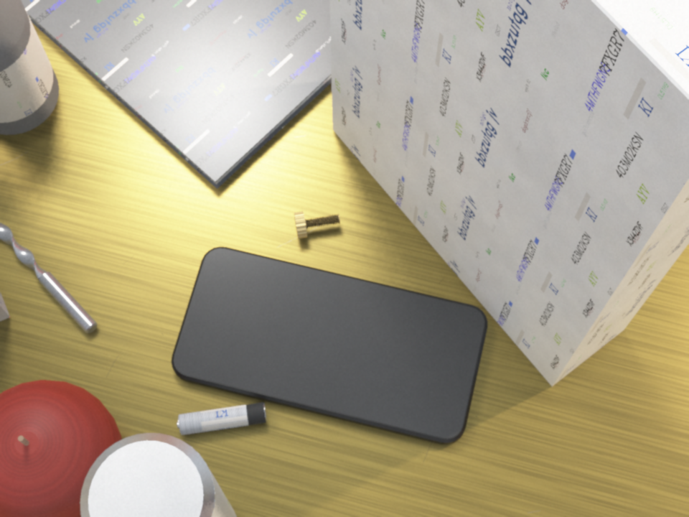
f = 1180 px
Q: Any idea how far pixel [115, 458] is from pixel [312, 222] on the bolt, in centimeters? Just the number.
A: 21
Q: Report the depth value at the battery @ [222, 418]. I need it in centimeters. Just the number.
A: 59.8
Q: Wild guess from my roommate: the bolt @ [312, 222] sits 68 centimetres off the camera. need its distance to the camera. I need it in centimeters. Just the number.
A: 63.7
